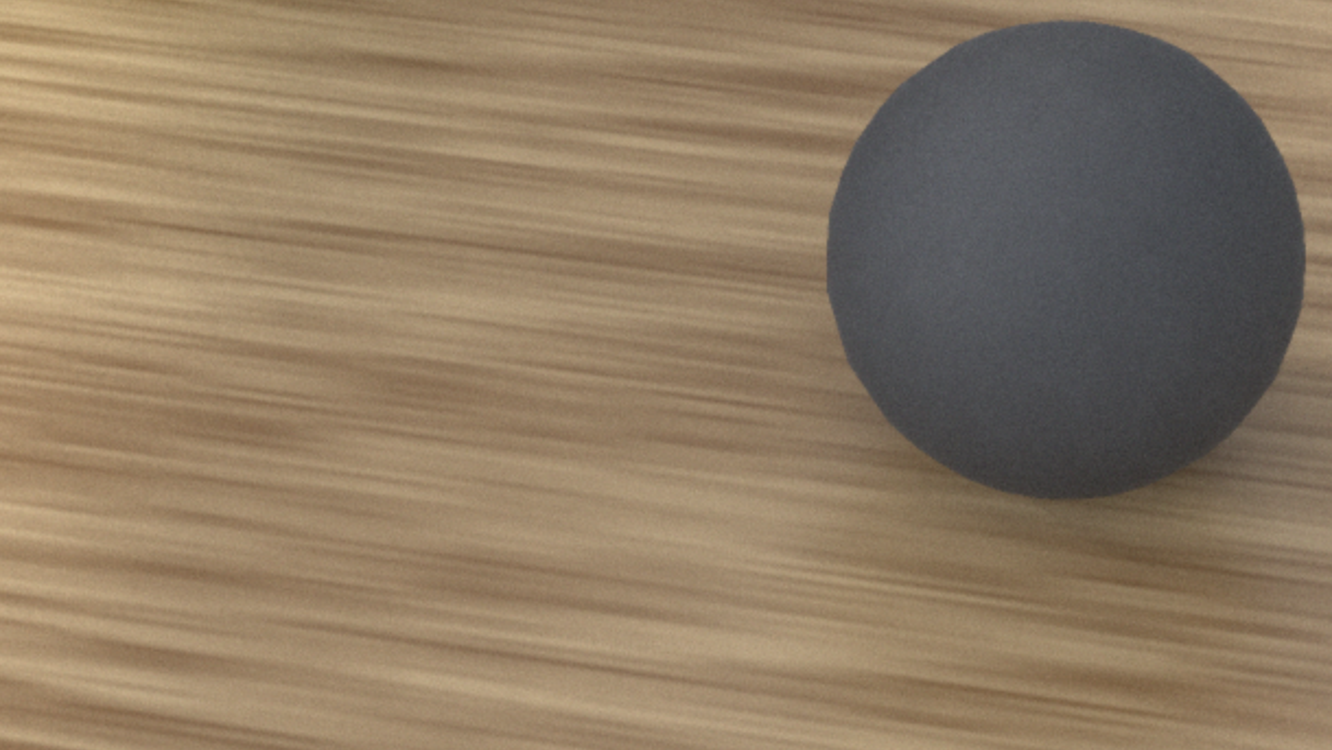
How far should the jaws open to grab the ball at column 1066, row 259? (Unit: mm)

55 millimetres.

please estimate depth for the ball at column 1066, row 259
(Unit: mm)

599 millimetres.

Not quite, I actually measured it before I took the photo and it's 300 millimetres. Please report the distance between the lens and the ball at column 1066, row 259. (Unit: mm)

300 millimetres.

